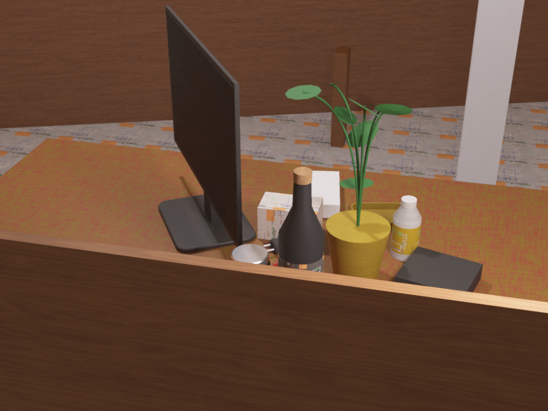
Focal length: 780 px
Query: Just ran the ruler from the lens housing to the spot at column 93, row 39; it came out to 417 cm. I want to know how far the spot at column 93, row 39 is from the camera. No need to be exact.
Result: 417 cm
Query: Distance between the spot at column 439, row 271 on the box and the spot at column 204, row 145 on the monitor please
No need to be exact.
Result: roughly 52 cm
